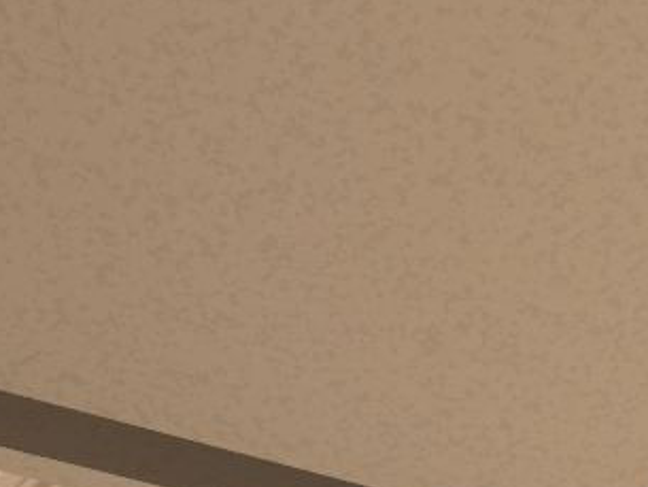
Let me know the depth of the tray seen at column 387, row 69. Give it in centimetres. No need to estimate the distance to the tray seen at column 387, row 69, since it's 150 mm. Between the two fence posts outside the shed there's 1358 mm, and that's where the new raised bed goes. 15 cm from the camera.
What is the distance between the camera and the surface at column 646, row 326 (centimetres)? It's 17.8 cm away.
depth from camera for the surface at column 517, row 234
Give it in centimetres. The depth is 16.8 cm.
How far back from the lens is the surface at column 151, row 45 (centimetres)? The depth is 15.1 cm.
